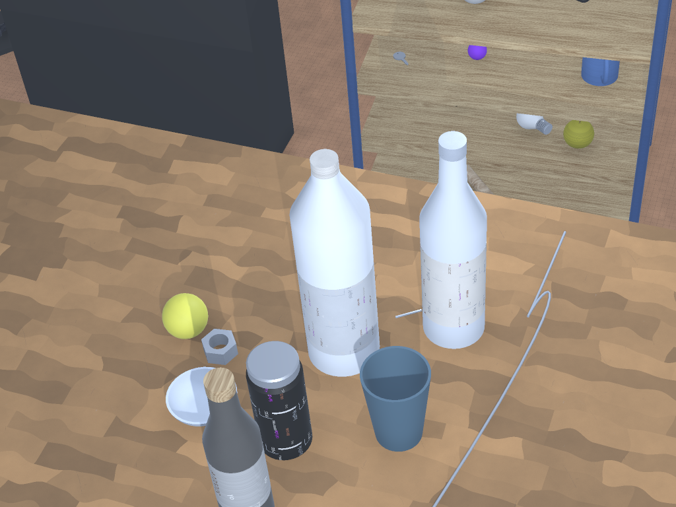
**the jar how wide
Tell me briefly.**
The jar: about 0.2 feet.

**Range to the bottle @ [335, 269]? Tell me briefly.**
4.5 feet, roughly.

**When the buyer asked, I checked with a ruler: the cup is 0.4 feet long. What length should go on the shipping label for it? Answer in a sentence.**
It's 0.4 feet long.

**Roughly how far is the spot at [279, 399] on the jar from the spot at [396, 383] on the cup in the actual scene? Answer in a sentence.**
I get 0.5 feet.

